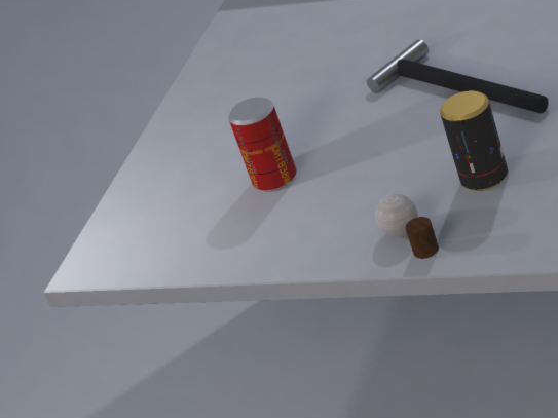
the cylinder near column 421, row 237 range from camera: 8.4 ft.
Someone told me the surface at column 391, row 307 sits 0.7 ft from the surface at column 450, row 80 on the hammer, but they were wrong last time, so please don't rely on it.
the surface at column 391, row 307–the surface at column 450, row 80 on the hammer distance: 2.5 ft.
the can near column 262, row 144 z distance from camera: 9.1 ft.
